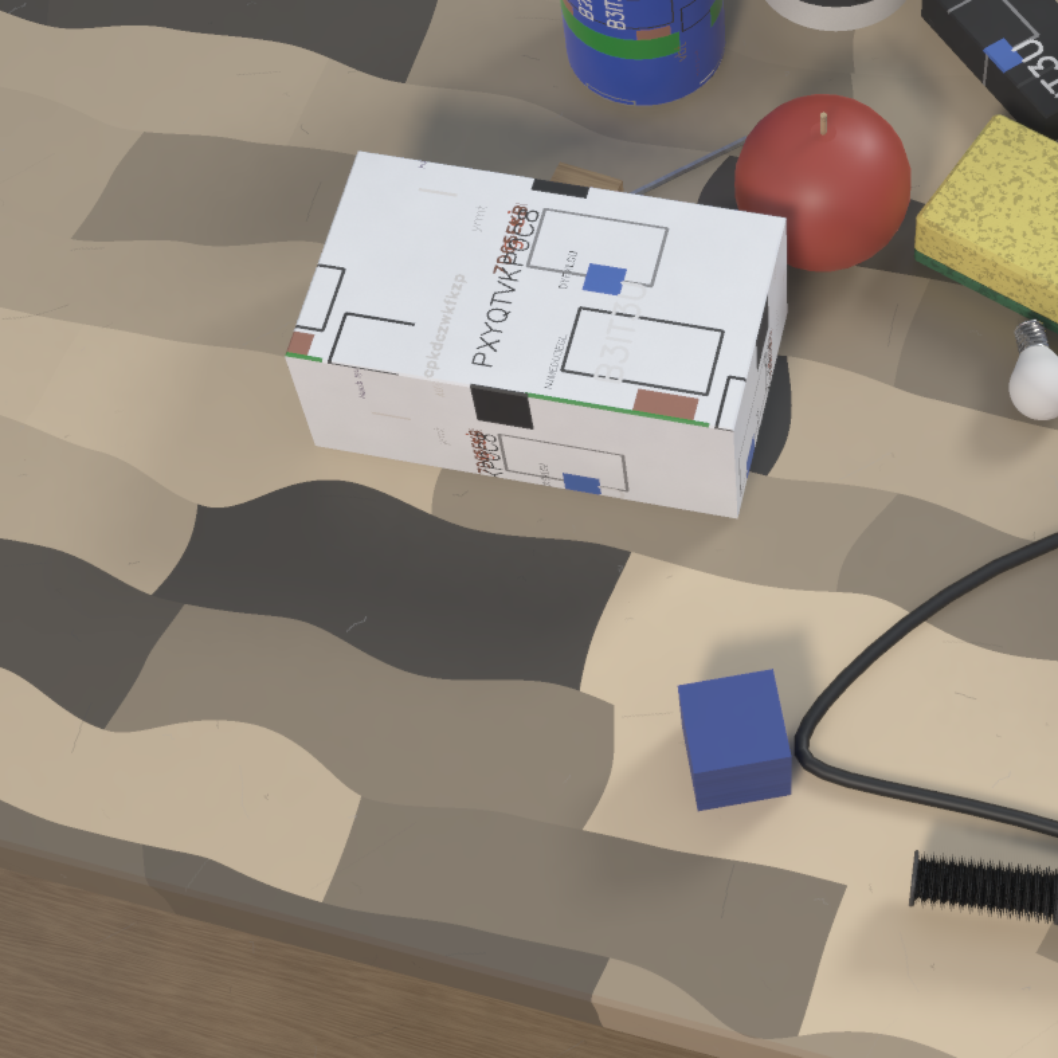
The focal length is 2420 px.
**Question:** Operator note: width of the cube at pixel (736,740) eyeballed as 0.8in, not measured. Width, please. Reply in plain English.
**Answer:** The physical width of the cube at pixel (736,740) comes out to 1.3in.

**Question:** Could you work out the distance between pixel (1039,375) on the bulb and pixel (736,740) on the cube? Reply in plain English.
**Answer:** In the real scene, pixel (1039,375) on the bulb and pixel (736,740) on the cube are separated by 7.4in, point to point.

